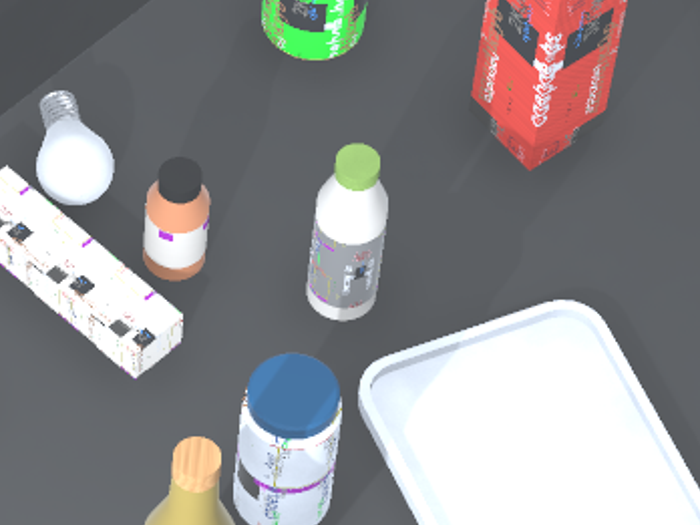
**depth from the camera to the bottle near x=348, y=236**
About 3.18 m.

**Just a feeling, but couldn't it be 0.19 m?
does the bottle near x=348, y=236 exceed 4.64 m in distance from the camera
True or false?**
False.

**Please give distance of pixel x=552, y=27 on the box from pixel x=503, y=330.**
About 0.21 m.

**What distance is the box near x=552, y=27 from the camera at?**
About 3.22 m.

